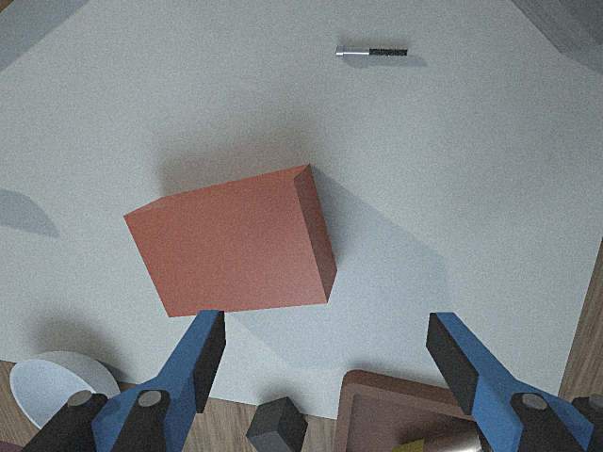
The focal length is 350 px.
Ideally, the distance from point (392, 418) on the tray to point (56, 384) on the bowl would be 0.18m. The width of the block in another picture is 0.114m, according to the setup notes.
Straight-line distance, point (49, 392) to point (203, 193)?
around 0.223m

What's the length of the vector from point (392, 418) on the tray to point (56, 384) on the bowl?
around 0.244m

